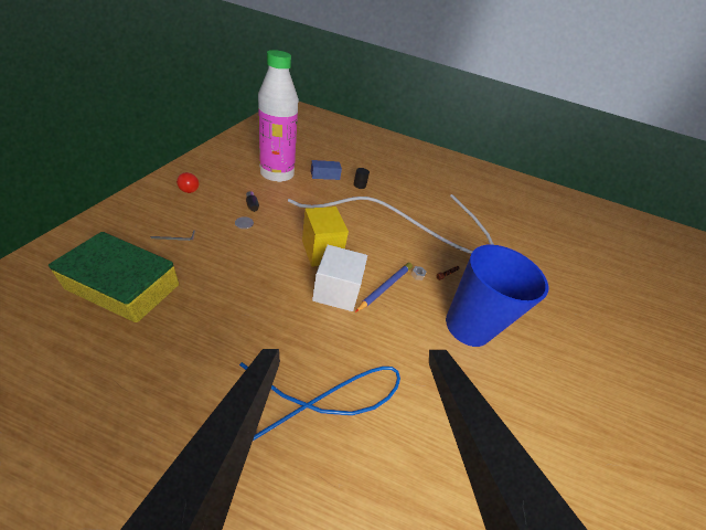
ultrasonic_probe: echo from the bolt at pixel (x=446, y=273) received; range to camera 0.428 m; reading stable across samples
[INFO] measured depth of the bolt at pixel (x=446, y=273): 0.428 m
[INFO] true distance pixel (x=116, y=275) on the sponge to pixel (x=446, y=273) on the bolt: 0.363 m
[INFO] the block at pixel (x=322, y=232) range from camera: 0.372 m
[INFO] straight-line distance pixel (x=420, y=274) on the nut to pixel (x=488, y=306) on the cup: 0.119 m
